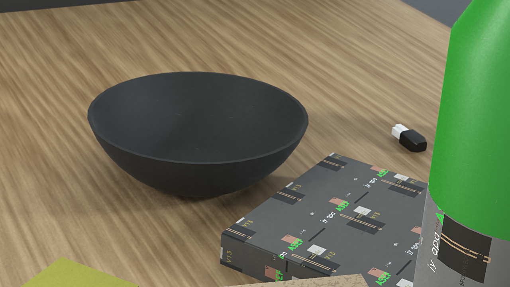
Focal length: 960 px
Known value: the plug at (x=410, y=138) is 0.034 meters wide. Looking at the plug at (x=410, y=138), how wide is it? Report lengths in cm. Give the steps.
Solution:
Physical size ≈ 3.4 cm (given)
So the width is 3.4 cm.
